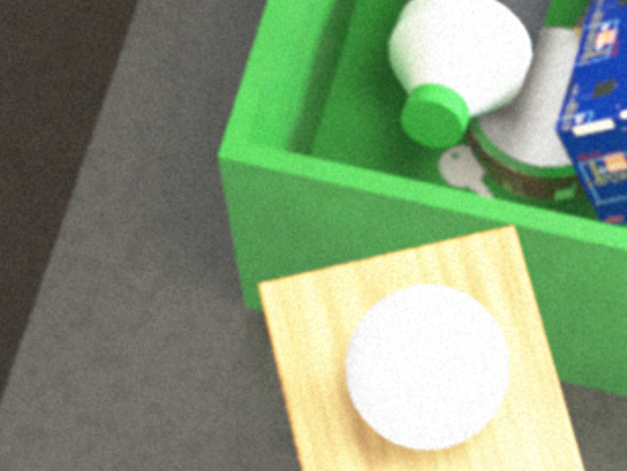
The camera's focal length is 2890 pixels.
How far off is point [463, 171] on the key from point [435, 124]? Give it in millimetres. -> 100 mm
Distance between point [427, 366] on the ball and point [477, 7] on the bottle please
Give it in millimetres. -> 379 mm
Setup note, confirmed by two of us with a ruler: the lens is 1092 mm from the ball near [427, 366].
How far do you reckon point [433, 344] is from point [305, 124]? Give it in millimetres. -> 449 mm
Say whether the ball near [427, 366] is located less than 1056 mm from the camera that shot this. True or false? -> False
